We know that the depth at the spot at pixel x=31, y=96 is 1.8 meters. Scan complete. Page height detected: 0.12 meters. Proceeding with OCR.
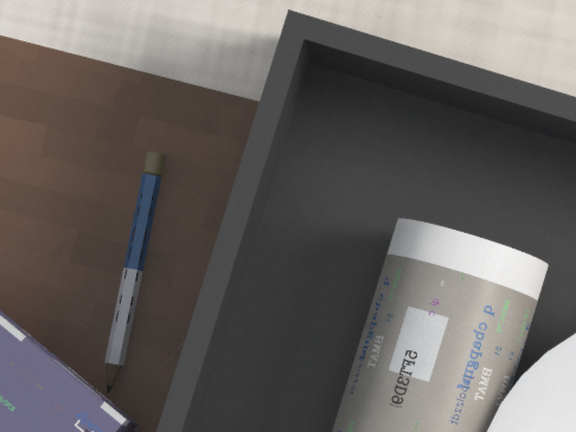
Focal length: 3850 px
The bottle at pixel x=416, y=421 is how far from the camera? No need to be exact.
Approx. 1.7 meters.
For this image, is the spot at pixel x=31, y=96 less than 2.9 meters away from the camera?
Yes.
